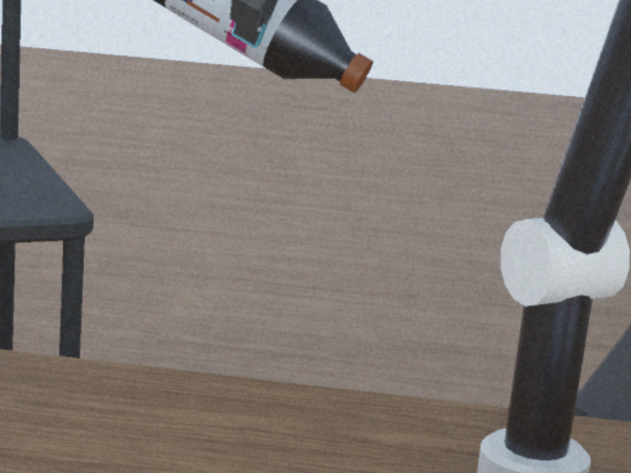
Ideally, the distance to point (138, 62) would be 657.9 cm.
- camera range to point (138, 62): 518.3 cm.
